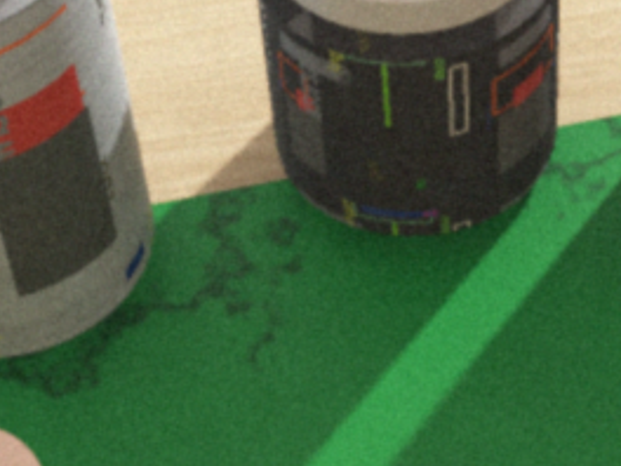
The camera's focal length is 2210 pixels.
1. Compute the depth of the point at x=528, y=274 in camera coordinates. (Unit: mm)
603
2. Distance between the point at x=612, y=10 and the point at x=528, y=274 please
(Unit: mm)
106
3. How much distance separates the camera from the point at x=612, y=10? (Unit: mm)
666
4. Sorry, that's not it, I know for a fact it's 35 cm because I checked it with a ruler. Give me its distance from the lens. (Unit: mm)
350
